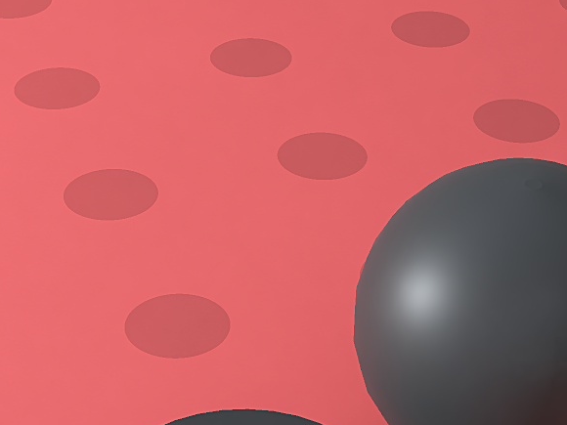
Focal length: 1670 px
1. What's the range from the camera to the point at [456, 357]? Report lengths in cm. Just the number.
26.3
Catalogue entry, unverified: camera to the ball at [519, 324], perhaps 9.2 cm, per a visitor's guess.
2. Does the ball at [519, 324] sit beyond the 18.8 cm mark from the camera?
Yes
